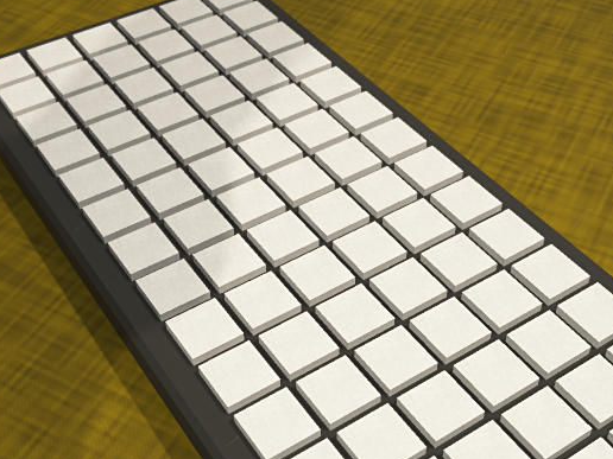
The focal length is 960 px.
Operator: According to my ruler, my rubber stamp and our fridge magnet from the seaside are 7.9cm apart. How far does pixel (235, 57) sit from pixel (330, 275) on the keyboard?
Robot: 11.9cm
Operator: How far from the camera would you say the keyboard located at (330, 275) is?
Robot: 28cm
